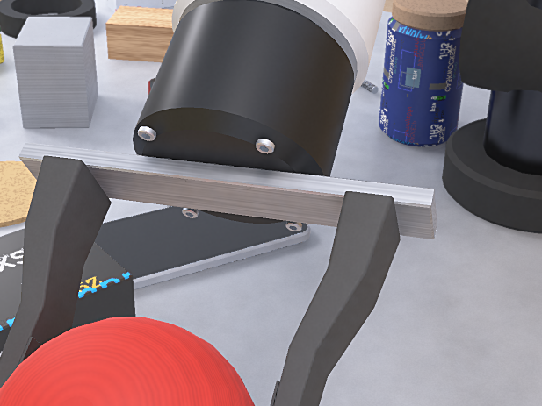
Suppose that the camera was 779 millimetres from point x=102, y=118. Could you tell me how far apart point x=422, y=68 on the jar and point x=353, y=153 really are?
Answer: 92 millimetres
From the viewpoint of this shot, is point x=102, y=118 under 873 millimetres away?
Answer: yes
